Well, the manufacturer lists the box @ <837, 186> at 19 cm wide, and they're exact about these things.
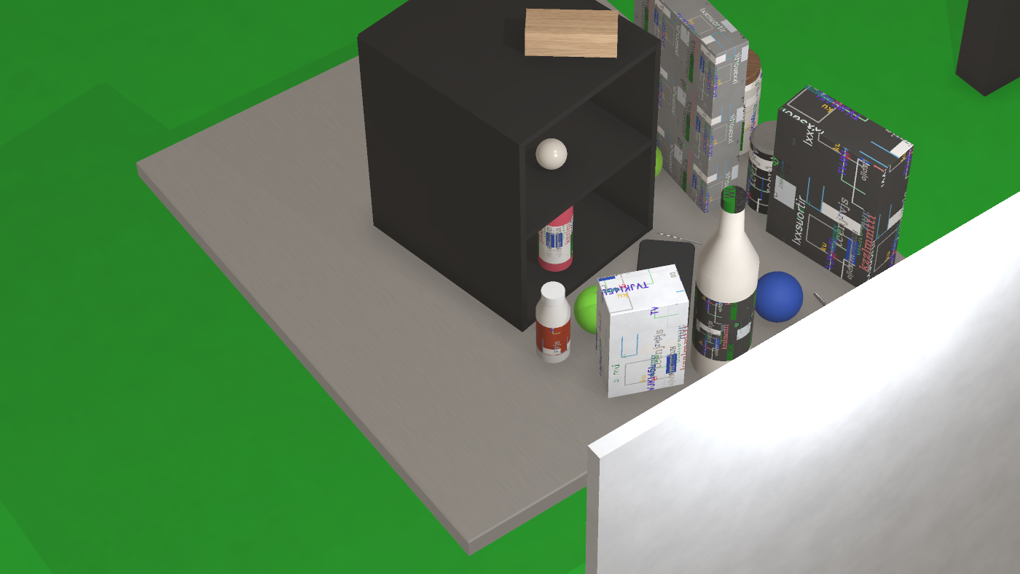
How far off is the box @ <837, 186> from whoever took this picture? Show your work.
Physical size = 19.0 cm (from the question)
Opposite edges: (771, 176), (905, 197)
Size in the image = √((905 − 771)² + (197 − 176)²) = 136 px
Focal length ≈ 2240 px
Depth = focal length × physical size ÷ size in the image = 2240 × 19.0 ÷ 136 = 312.9 cm
